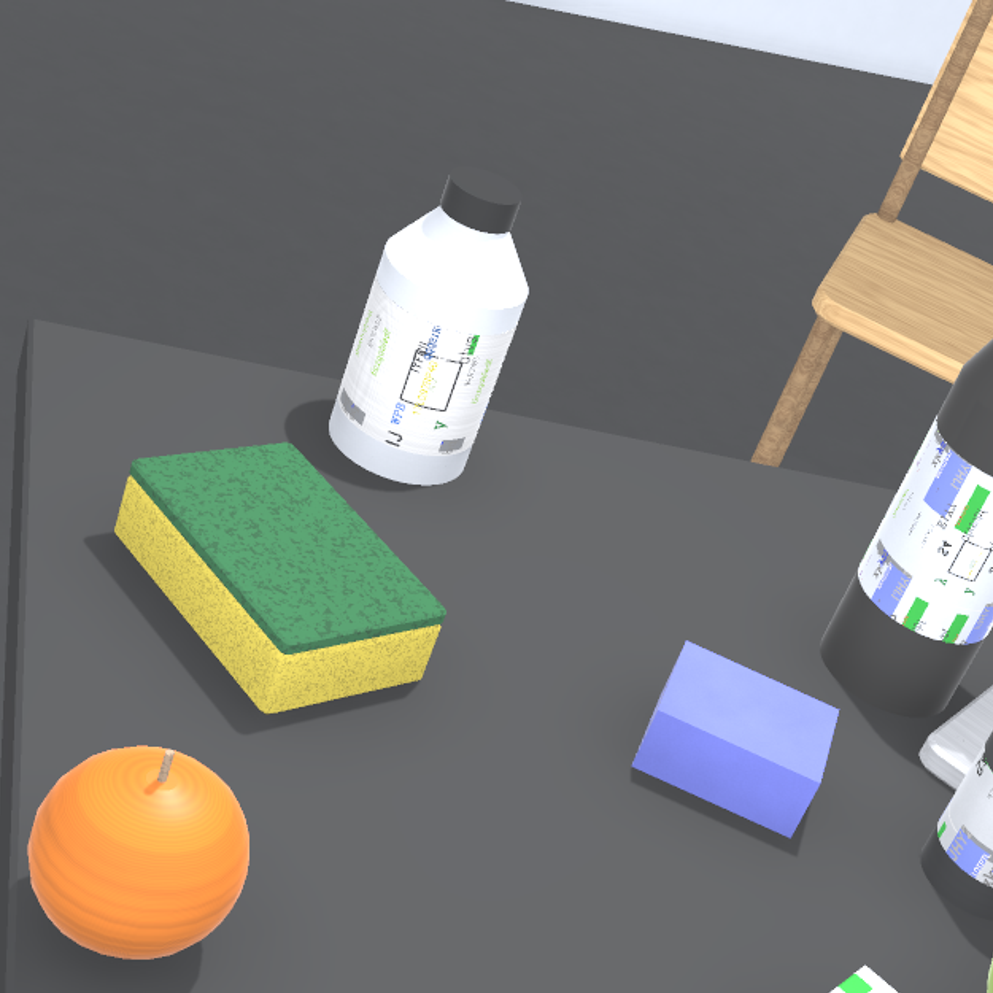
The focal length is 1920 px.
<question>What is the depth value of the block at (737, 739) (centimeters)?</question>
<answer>68.9</answer>
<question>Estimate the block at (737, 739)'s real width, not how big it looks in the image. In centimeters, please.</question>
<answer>6.4</answer>
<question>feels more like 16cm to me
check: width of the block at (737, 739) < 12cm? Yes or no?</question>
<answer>yes</answer>
